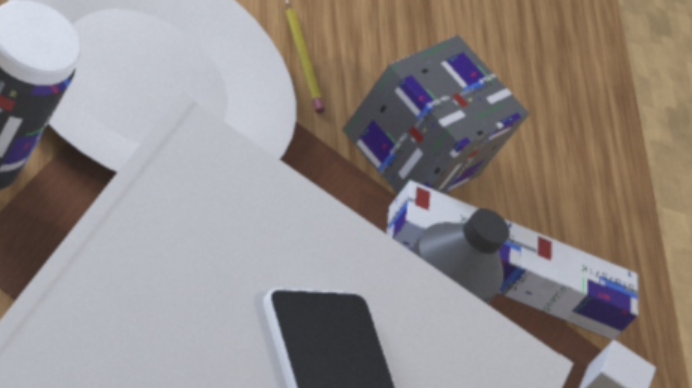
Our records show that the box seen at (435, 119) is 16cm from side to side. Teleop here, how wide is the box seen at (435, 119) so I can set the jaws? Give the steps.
Physical size ≈ 16.0 cm (from the question)
Answer: 16.0 cm
